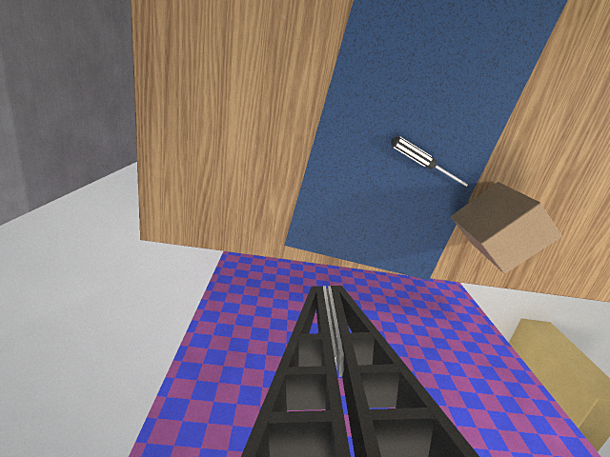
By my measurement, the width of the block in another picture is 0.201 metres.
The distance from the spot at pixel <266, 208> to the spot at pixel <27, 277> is 1.479 metres.
